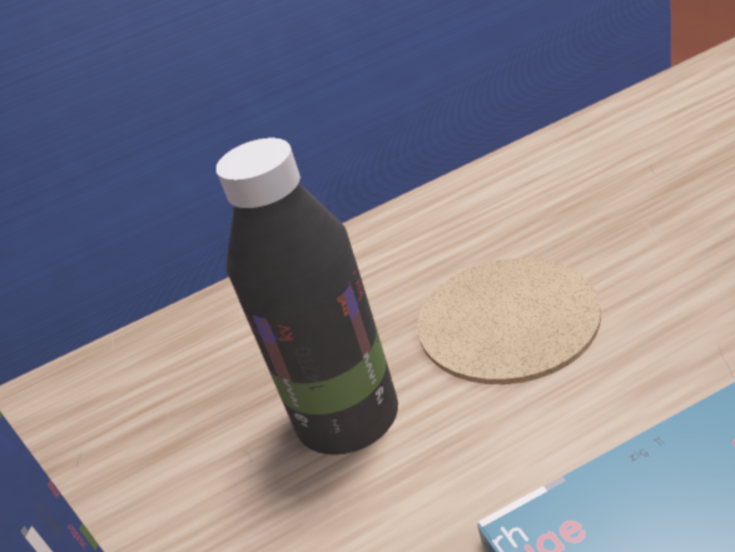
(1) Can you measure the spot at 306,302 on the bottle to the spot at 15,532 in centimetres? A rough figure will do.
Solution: 14 centimetres
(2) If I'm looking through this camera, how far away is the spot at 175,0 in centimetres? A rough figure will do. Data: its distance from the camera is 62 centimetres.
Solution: 62 centimetres
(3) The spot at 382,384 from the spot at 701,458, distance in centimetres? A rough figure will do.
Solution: 14 centimetres
